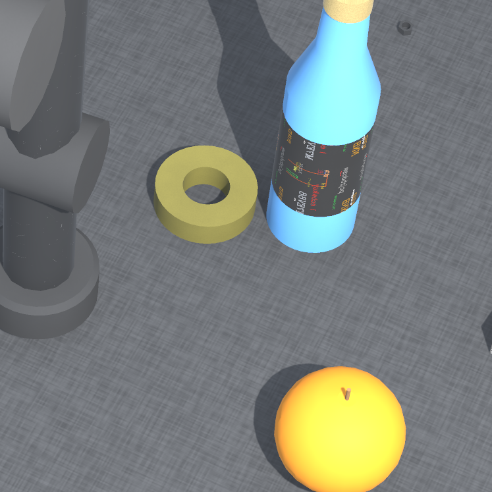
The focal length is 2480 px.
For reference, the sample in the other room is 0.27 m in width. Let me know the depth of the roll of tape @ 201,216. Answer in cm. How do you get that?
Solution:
Actual size ~ 6.8 cm
Edge pixels: (155, 189), (256, 199)
Size in pixels = sqrt((256 - 155)**2 + (199 - 189)**2) = 101 px
Depth = focal length * actual size / size in pixels = 2480 * 6.8 / 101 = 167.0 cm
